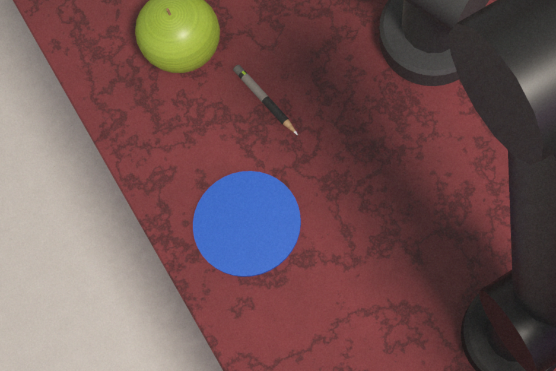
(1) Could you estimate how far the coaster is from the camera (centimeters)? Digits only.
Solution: 84.7
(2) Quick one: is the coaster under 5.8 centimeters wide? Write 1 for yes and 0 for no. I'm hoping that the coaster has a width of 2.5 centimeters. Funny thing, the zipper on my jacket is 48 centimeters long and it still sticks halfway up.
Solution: 0
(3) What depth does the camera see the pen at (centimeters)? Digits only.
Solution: 88.5
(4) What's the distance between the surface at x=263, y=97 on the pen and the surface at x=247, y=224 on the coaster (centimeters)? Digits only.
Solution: 12.9
